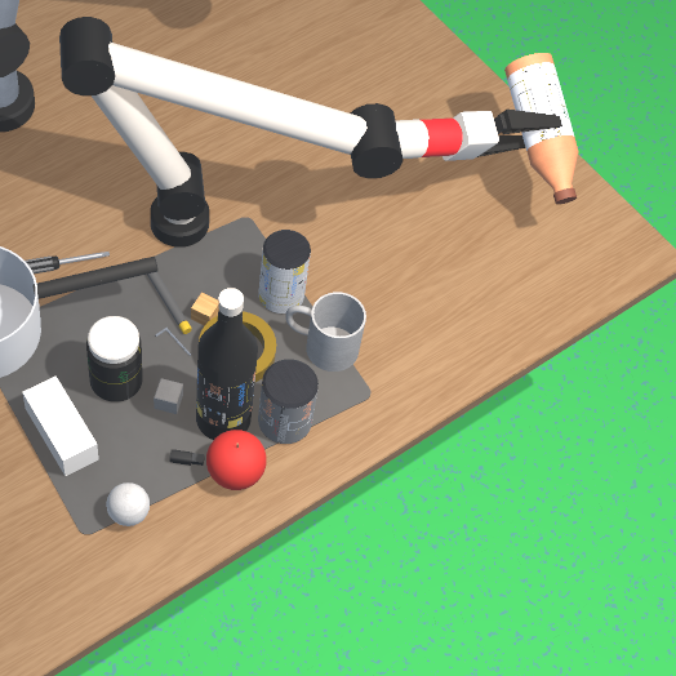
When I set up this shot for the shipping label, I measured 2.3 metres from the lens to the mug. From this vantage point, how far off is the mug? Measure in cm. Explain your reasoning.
Distance from the camera = 230.0 cm (given)
No estimate is needed, so the answer is 230.0 cm.
